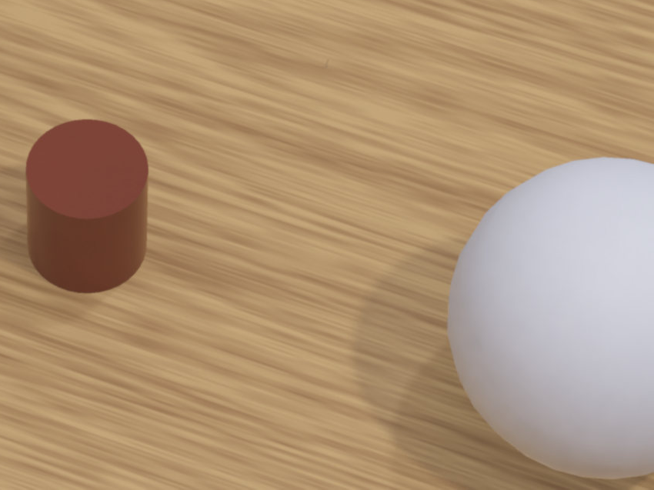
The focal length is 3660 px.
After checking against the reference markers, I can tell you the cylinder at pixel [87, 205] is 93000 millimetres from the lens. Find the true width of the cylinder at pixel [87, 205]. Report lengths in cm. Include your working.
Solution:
93000 millimetres can't be right, so I'll go by the picture.
Distance ≈ 78.8 cm
Edges: (27, 206), (147, 206)
Size in pixels = 147 - 27 = 120 px
Physical size = distance * size in pixels / focal length = 78.8 * 120 / 3660 = 2.6 cm
